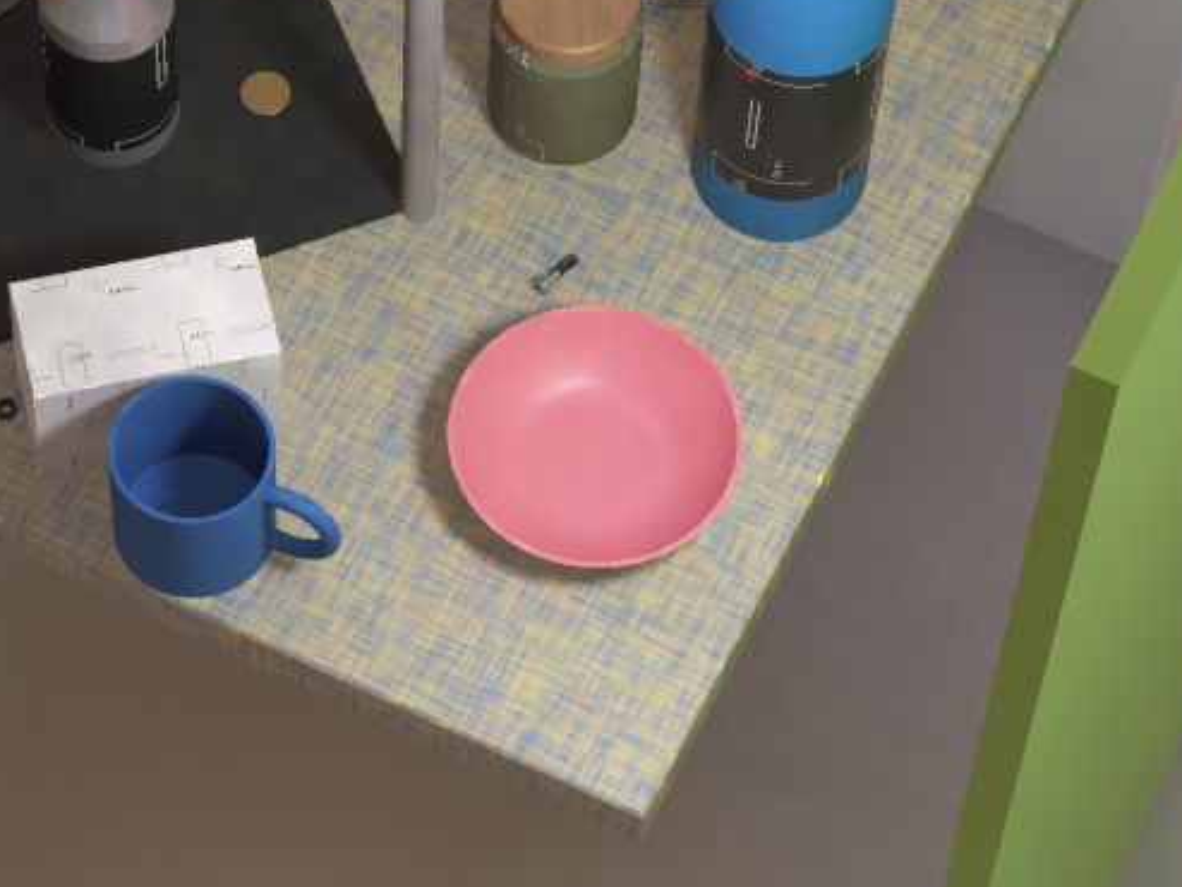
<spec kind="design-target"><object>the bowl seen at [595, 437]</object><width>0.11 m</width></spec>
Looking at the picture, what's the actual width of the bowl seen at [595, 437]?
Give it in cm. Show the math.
Depth ≈ 266.7 cm
Edges: (449, 437), (742, 437)
Apparent size = 742 - 449 = 293 px
Focal length ≈ 5570 px
Real size = depth * apparent size / focal length = 266.7 * 293 / 5570 = 14.0 cm
